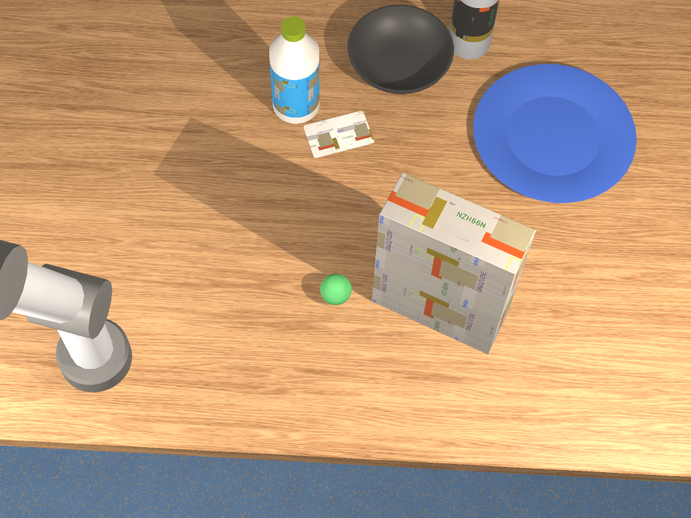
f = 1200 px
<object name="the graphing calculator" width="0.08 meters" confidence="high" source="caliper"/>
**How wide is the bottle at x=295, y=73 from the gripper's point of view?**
about 0.06 meters

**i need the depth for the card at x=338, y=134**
about 1.64 meters

